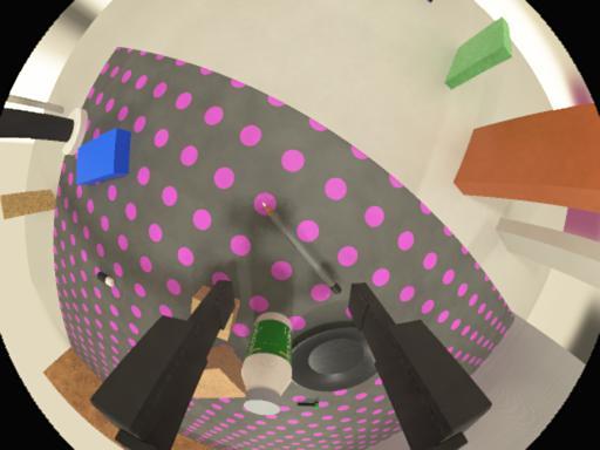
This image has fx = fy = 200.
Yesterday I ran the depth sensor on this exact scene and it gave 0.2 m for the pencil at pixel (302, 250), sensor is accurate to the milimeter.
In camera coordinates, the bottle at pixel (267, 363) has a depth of 0.14 m.
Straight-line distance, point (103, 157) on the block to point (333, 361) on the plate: 0.42 m.
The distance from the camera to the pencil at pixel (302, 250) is 0.2 m.
